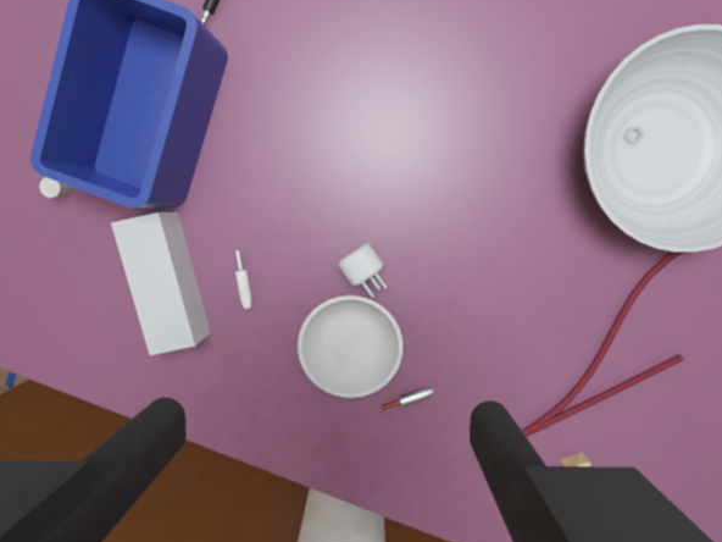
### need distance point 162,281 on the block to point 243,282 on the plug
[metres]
0.062

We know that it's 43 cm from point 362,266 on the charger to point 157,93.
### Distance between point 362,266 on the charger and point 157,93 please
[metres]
0.43

